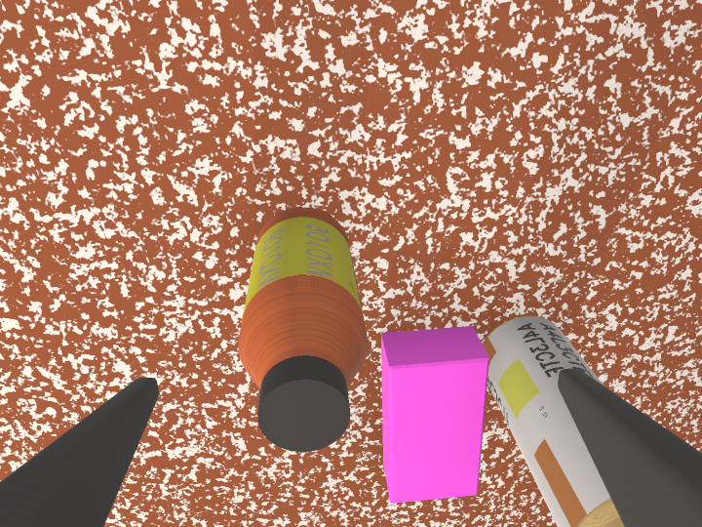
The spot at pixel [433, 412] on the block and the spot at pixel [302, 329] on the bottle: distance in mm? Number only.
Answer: 144
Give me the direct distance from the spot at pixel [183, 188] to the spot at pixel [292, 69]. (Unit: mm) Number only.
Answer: 80
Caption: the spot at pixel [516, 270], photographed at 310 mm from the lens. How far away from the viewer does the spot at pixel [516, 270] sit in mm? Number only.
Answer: 310
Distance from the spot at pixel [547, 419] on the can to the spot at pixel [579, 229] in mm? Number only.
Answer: 110
